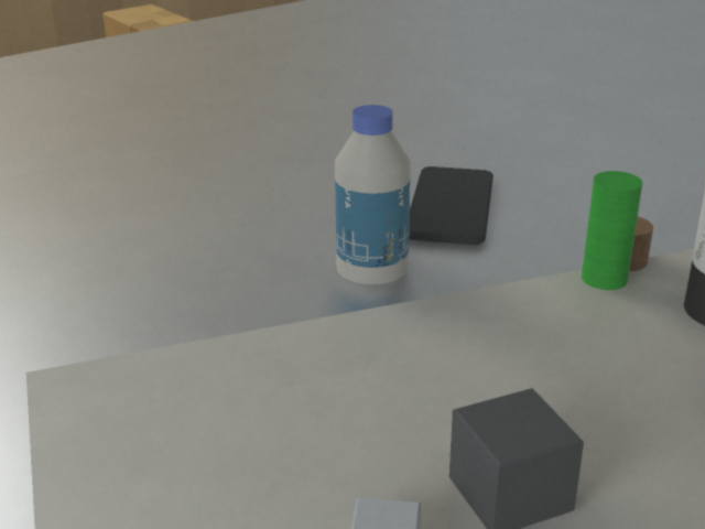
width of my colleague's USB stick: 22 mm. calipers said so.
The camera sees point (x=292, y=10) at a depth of 1485 mm.
